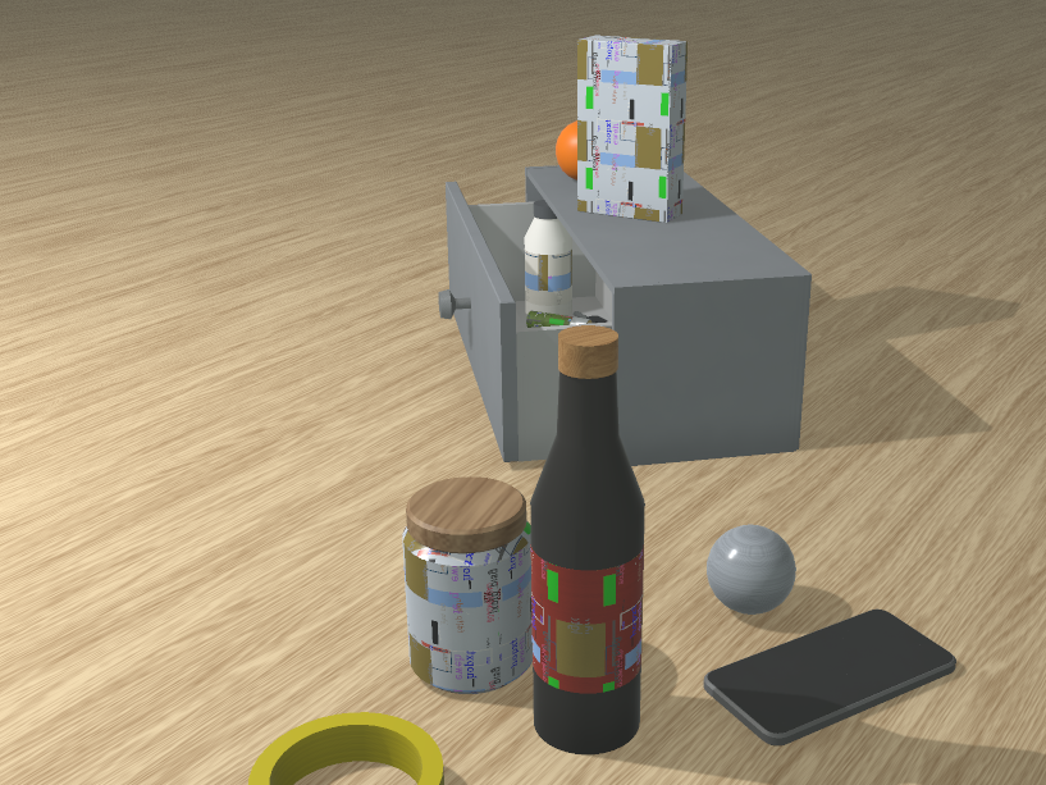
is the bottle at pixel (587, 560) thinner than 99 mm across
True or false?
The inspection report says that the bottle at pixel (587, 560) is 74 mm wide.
true

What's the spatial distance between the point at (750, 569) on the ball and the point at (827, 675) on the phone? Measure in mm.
104 mm

